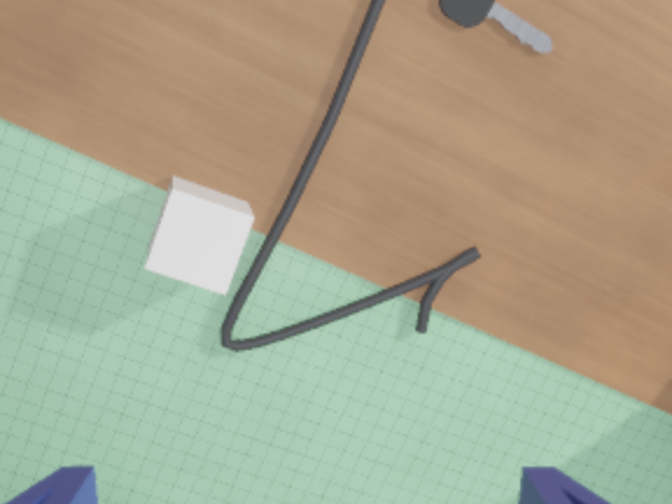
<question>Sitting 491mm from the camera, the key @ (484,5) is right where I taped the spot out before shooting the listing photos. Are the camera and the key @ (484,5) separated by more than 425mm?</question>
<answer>yes</answer>
